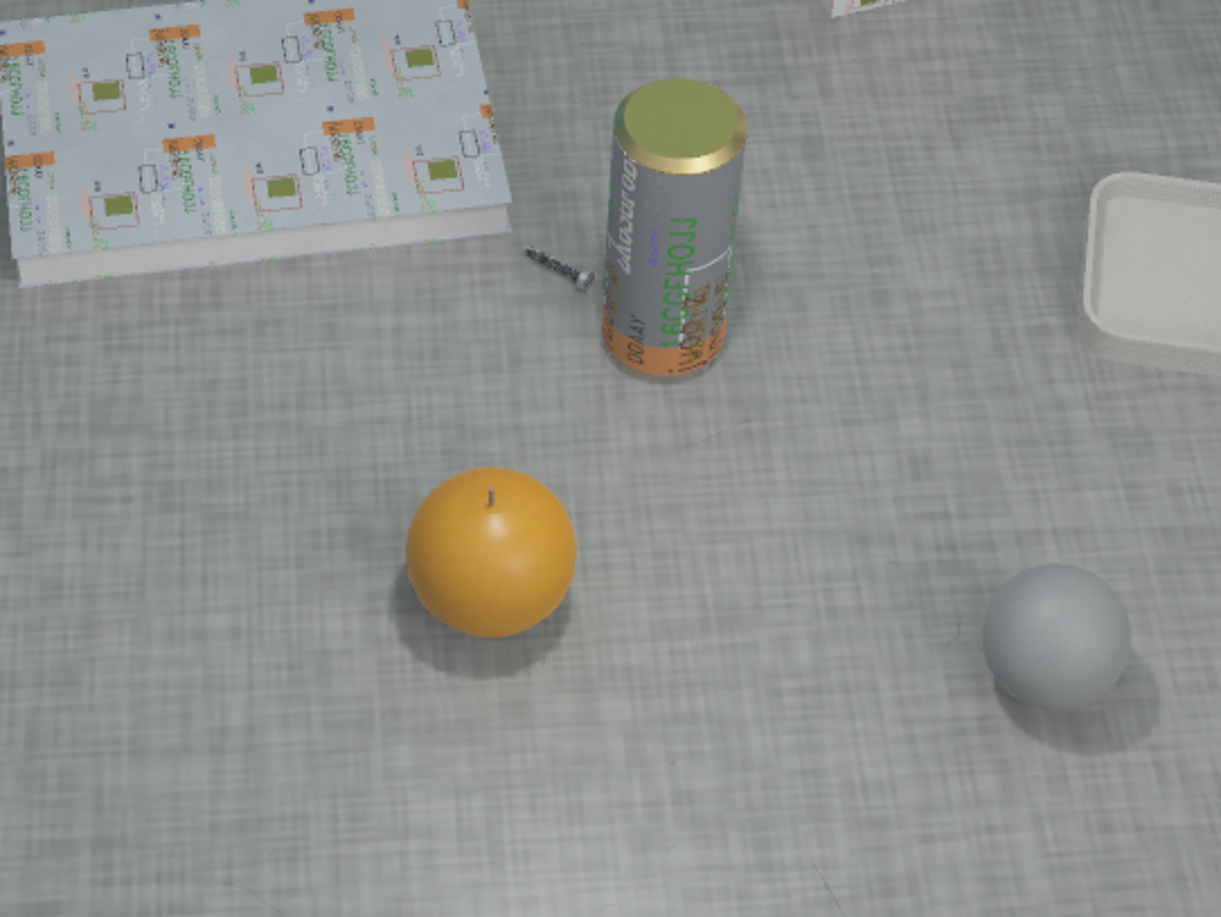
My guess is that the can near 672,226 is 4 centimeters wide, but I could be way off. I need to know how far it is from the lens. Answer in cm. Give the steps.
Actual size ≈ 5.1 cm
Endpoints: (609, 225), (734, 233)
Size in the image = √((734 - 609)² + (233 - 225)²) = 125 px
Focal length ≈ 2850 px
Depth = focal length × actual size / size in the image = 2850 × 5.1 / 125 = 116.3 cm
